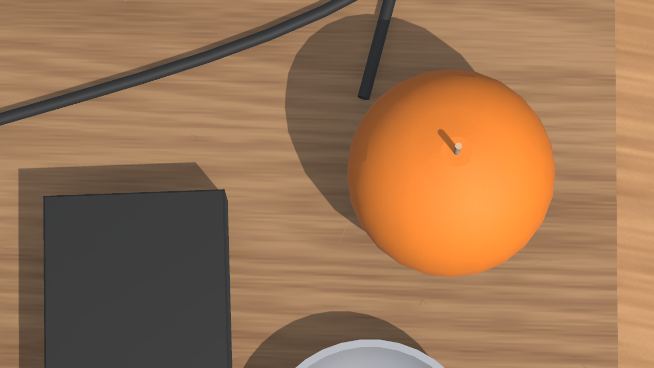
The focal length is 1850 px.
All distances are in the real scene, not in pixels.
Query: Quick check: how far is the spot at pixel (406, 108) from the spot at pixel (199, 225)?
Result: Approx. 0.1 metres.
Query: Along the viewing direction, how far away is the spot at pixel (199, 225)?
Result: Approx. 0.744 metres.
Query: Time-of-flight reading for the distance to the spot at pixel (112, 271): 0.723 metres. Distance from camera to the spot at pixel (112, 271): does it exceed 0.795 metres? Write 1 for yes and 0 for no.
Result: 0
